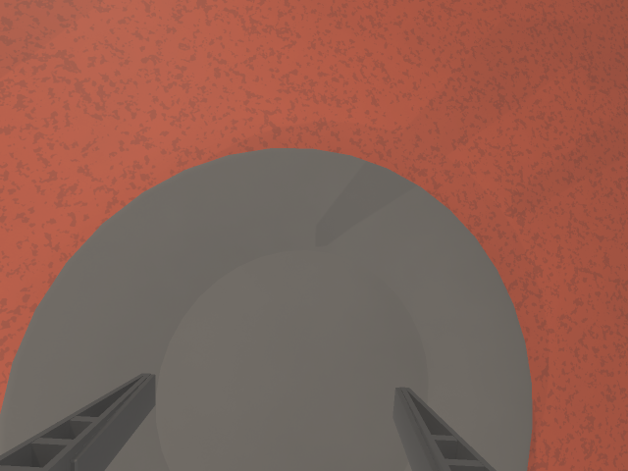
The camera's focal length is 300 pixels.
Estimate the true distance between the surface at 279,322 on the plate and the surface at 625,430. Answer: 259 mm
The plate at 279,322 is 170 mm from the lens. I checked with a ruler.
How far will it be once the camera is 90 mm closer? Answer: 80 mm
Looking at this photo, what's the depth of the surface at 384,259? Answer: 184 mm
